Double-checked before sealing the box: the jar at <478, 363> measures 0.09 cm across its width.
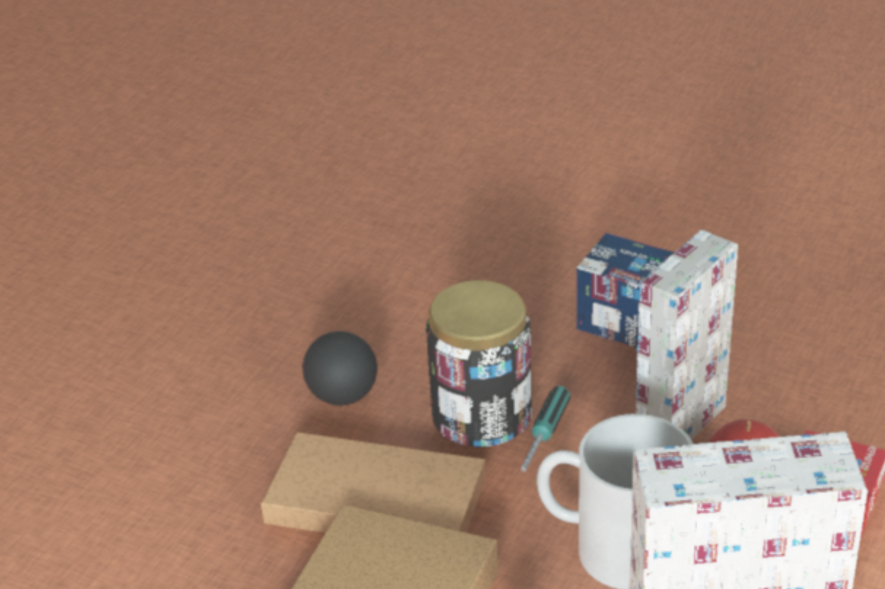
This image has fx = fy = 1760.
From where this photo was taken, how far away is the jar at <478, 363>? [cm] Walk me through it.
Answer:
0.09 cm can't be right, so I'll go by the picture.
Actual size ≈ 8.5 cm
Opposite edges: (429, 364), (530, 361)
Apparent size = √((530 - 429)² + (364 - 361)²) = 101 px
Depth = focal length · actual size / apparent size = 1760 · 8.5 / 101 = 148.1 cm
